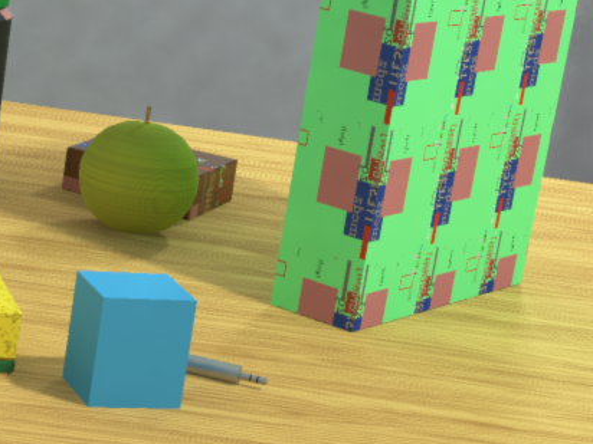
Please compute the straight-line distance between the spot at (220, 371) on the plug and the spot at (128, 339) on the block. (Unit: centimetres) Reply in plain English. About 7.7cm apart.
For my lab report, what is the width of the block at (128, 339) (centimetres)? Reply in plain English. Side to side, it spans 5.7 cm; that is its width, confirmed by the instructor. 5.7cm
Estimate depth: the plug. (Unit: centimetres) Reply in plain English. It's 105.9cm away.
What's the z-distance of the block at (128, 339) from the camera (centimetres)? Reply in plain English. It's 99.7cm away.
